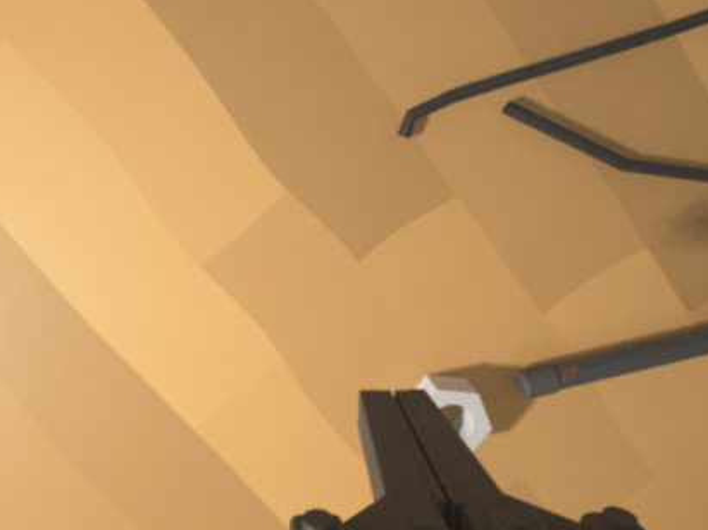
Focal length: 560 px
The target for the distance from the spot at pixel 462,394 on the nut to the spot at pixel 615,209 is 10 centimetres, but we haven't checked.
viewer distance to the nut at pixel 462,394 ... 20 centimetres.
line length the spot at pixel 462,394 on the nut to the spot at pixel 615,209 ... 9 centimetres.
